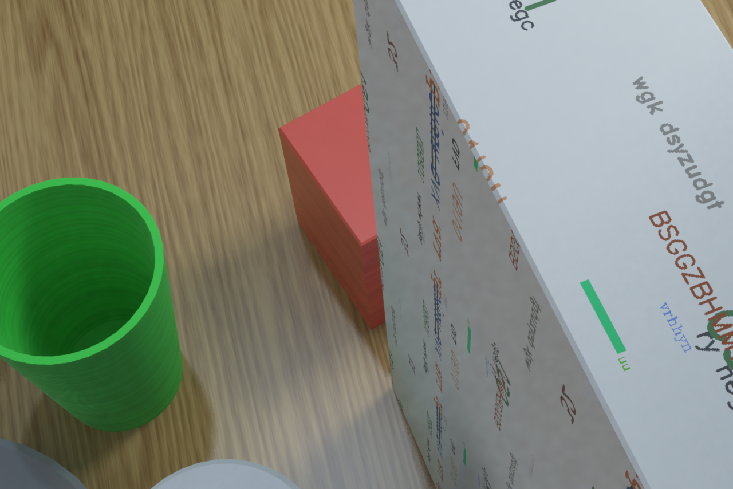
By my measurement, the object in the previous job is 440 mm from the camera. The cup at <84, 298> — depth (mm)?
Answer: 532 mm
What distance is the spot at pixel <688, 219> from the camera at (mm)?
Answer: 239 mm
